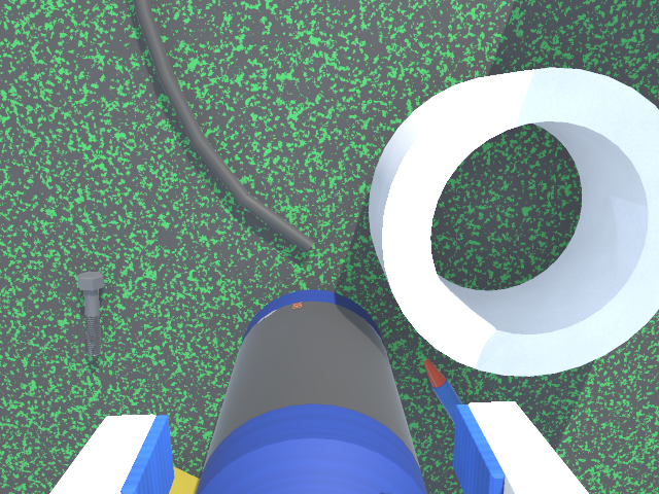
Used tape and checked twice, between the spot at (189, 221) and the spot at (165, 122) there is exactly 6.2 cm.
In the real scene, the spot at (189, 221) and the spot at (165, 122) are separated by 6.2 cm, point to point.
